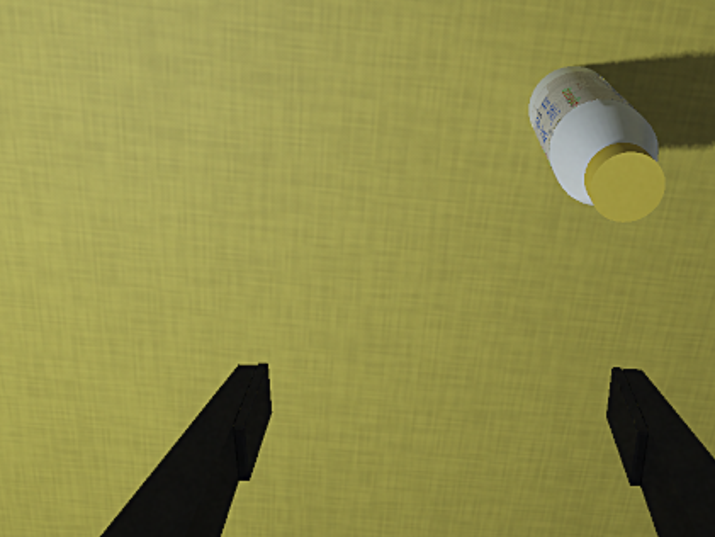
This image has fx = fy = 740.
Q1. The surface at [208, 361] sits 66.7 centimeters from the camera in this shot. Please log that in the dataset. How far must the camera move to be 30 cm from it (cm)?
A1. That would be 36.7 cm.

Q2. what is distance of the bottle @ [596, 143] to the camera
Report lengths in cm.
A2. 40.2 cm.

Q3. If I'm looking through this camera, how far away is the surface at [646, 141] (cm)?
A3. It's 40.5 cm away.

